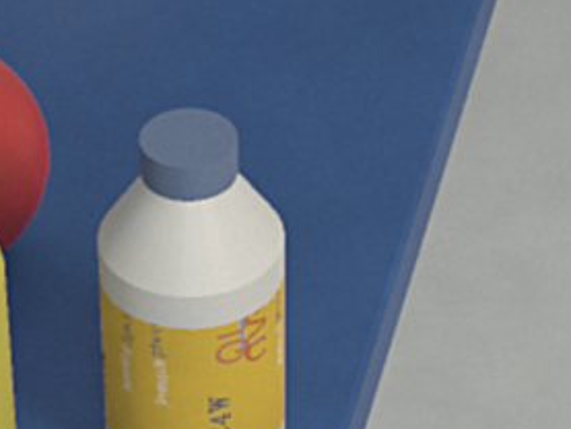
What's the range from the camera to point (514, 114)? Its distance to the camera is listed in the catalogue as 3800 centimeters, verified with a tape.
It looks closer to 264.9 centimeters, so I'd double-check that 3800 centimeters.
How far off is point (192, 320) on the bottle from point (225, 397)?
around 3.5 centimeters
